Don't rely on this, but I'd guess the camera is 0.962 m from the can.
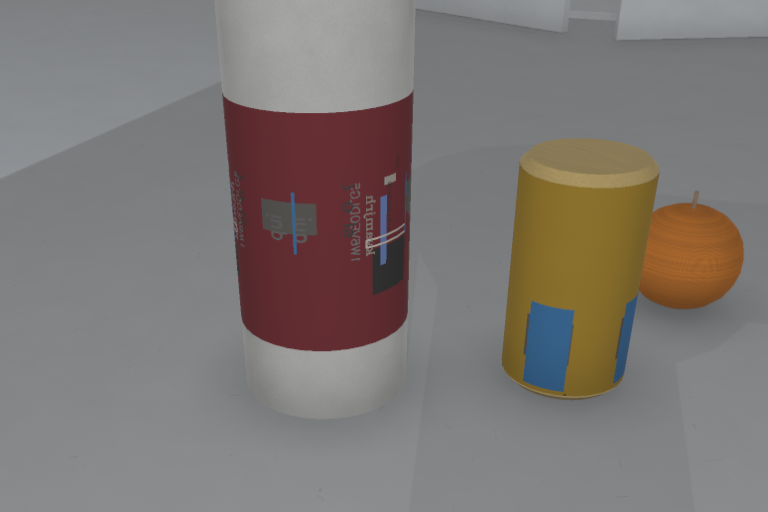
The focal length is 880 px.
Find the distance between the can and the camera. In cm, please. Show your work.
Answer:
Actual size ≈ 6.3 cm
Opposite edges: (511, 257), (640, 279)
Apparent size = √((640 − 511)² + (279 − 257)²) = 131 px
Distance from the camera = focal length × actual size / apparent size = 880 × 6.3 / 131 = 42.3 cm
